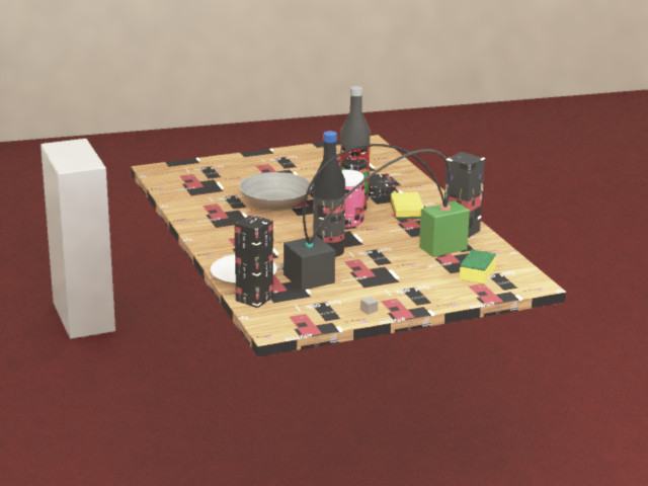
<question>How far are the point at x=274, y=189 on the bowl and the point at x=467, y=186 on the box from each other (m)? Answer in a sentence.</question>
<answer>In the real scene, the point at x=274, y=189 on the bowl and the point at x=467, y=186 on the box are separated by 0.56 m, point to point.</answer>
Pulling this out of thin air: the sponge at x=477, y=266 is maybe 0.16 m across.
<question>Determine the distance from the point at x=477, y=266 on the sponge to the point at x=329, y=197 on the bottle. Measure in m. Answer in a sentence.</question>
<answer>In the real scene, the point at x=477, y=266 on the sponge and the point at x=329, y=197 on the bottle are separated by 0.38 m, point to point.</answer>
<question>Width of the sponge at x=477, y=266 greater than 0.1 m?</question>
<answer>no</answer>
